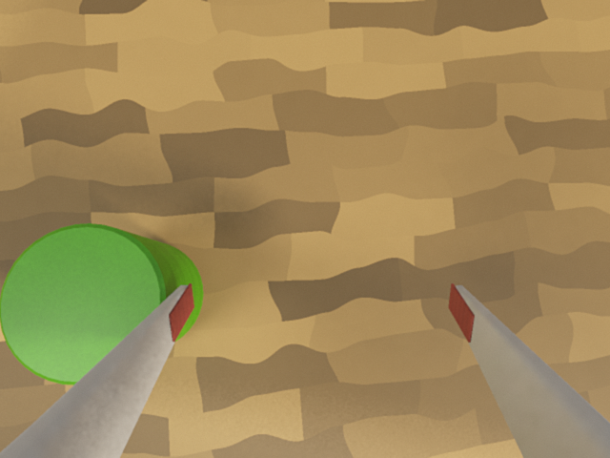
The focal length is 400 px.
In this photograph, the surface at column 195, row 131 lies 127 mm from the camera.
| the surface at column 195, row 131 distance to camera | 127 mm |
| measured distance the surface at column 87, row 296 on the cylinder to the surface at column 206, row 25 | 95 mm |
